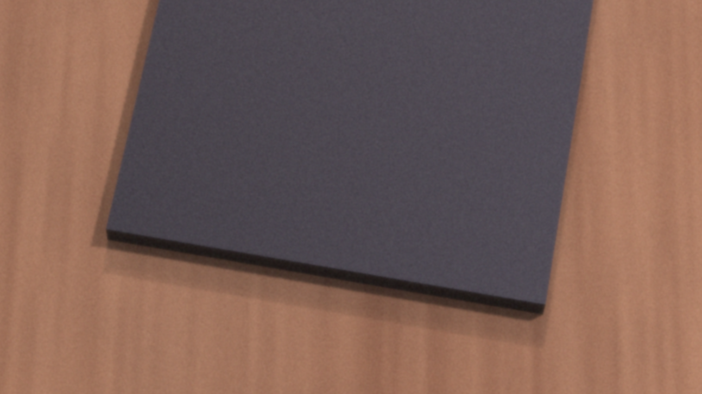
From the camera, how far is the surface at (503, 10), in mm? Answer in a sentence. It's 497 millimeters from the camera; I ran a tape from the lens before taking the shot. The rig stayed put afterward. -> That's 497 millimeters.
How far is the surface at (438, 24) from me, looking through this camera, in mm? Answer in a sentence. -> It's 495 millimeters away.
